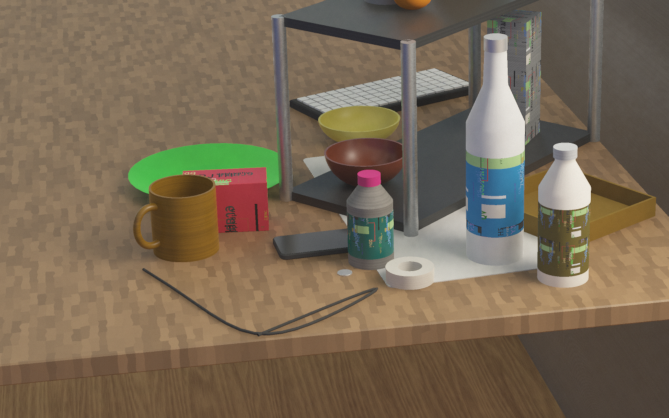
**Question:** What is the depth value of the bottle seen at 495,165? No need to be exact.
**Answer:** 2.2 metres

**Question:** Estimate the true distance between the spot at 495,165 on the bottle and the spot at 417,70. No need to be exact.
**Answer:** 0.9 metres

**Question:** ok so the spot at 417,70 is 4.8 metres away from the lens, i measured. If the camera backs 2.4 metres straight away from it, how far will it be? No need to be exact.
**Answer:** 7.2 metres

